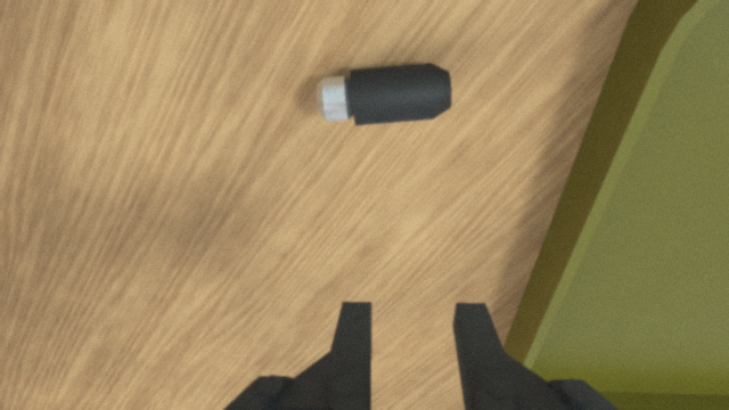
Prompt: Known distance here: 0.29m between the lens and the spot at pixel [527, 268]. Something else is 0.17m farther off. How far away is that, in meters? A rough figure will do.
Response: 0.46m

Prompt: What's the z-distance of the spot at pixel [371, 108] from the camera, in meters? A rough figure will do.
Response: 0.2m

